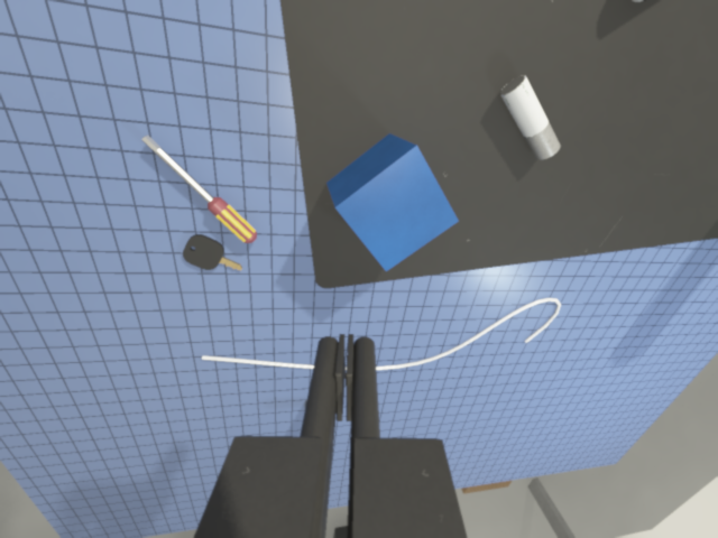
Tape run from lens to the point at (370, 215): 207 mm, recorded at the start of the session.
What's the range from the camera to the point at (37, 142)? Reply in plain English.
The point at (37, 142) is at a depth of 207 mm.

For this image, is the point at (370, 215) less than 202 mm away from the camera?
no

